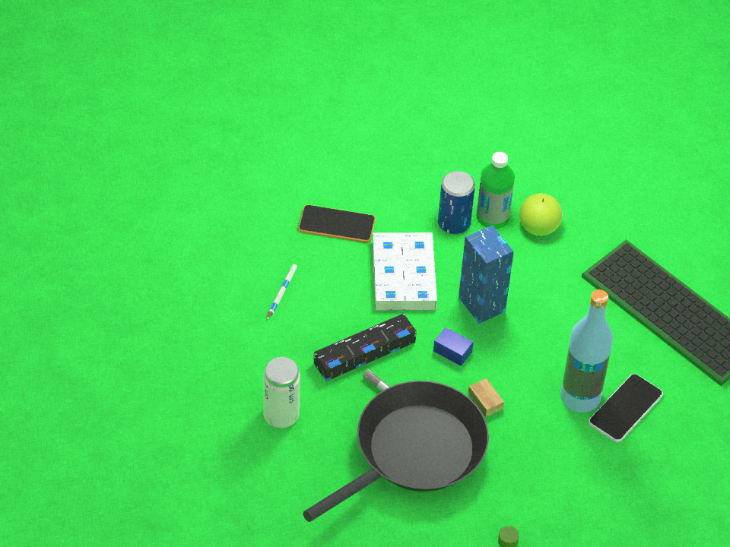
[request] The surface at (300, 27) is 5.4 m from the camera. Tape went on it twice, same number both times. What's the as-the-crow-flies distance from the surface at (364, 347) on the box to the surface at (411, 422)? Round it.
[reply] approx. 0.2 m
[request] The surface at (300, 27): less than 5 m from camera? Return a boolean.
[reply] false
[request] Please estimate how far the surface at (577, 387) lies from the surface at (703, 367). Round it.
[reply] approx. 0.3 m
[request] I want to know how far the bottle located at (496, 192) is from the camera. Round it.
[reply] approx. 4.9 m
